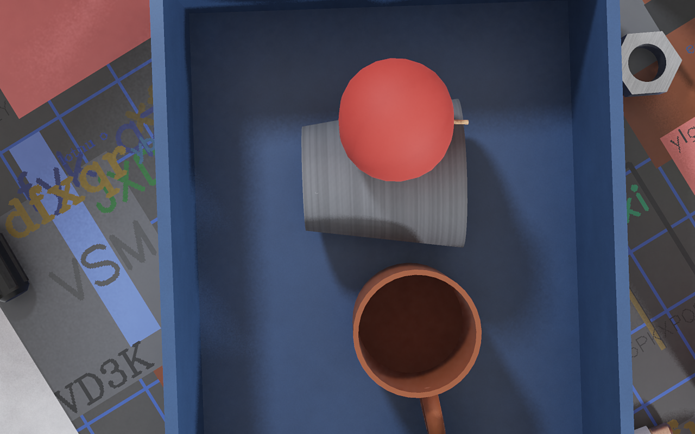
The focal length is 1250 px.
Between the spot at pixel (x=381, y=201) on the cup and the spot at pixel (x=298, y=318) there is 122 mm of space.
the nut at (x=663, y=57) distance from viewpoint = 796 mm
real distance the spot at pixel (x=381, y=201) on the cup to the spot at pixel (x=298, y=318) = 122 mm
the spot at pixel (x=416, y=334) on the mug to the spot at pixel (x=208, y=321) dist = 136 mm
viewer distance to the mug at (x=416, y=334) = 805 mm
